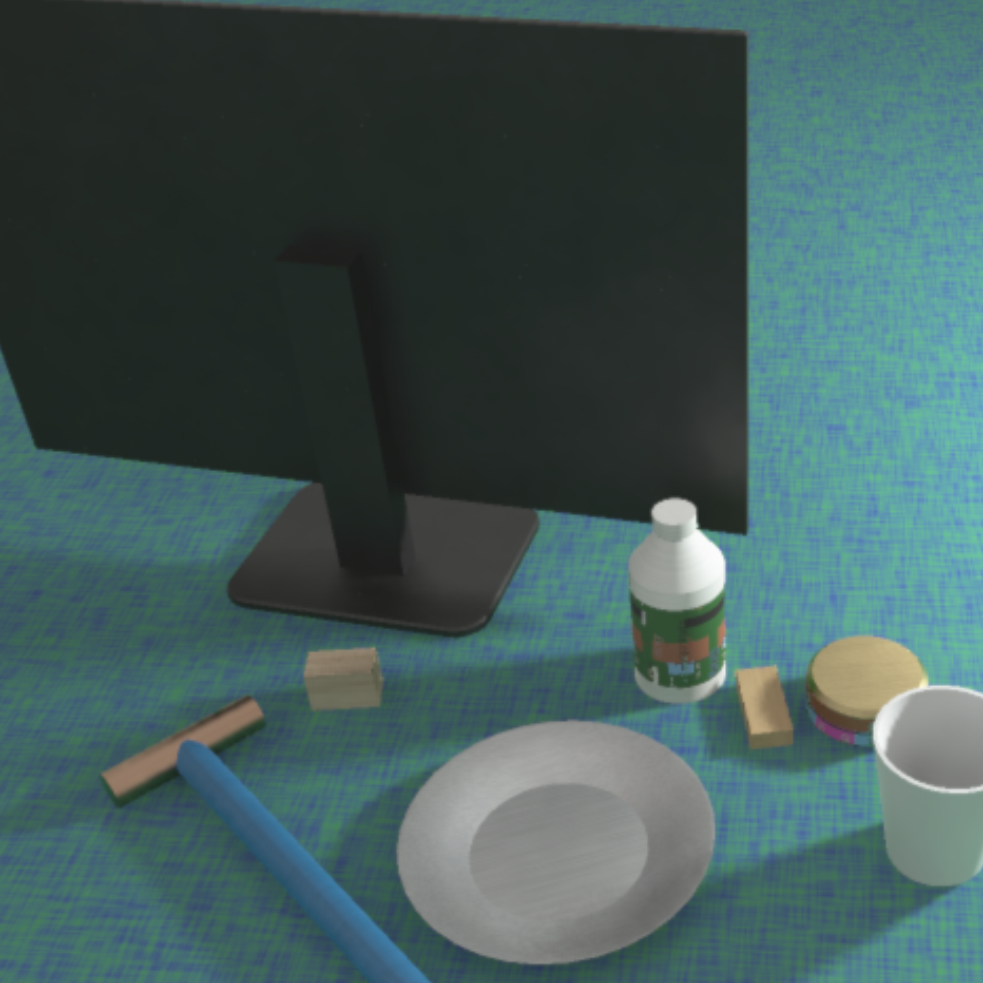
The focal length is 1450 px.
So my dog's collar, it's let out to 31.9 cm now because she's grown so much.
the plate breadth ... 20 cm
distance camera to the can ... 101 cm
